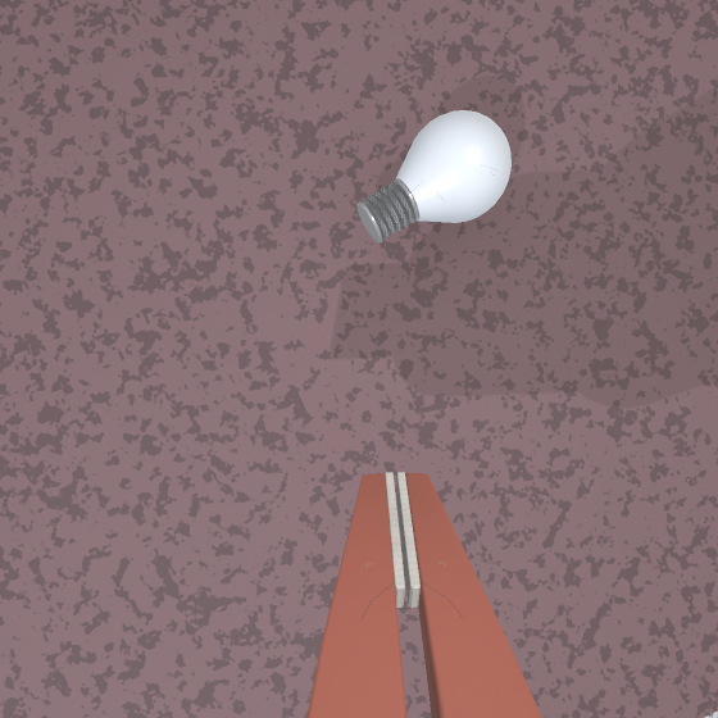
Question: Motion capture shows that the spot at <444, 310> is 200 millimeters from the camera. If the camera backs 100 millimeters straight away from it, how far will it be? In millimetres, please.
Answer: 300

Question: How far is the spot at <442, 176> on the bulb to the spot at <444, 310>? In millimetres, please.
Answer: 59

